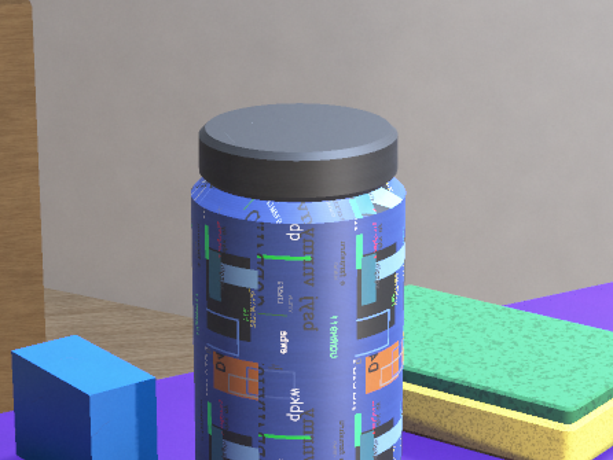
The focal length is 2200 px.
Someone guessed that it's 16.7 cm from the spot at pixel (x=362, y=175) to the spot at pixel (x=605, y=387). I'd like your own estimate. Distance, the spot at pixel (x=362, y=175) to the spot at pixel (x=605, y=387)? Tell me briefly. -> roughly 13 cm
